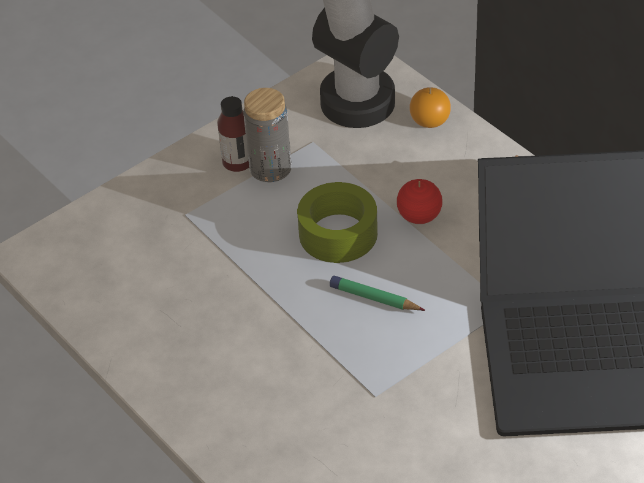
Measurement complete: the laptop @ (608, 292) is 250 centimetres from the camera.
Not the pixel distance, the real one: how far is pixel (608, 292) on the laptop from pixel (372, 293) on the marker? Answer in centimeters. ~37cm
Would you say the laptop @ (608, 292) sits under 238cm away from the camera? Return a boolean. false
